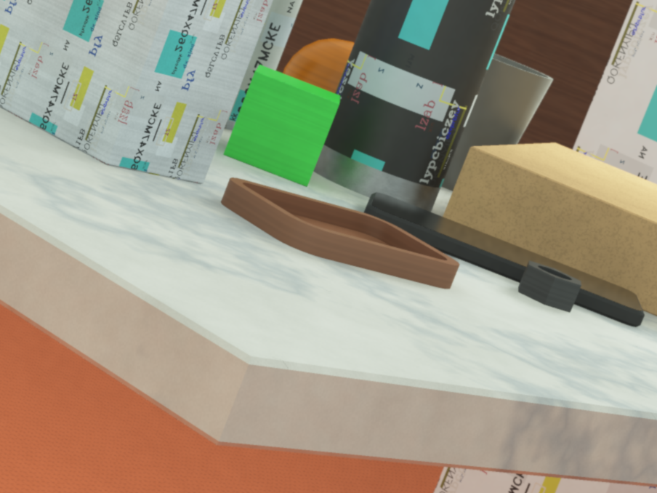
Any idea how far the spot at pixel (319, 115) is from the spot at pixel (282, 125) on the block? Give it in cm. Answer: 1.9 cm
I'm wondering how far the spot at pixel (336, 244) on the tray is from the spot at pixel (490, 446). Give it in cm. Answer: 15.8 cm
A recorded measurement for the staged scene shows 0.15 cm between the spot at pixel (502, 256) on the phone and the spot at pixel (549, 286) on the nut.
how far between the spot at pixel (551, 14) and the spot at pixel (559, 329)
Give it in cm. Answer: 308.9 cm
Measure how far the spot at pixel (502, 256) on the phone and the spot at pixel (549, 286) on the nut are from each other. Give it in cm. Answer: It looks closer to 4.9 cm, so I'd double-check that 0.15 cm.
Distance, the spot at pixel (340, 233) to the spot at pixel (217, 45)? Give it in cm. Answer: 10.2 cm
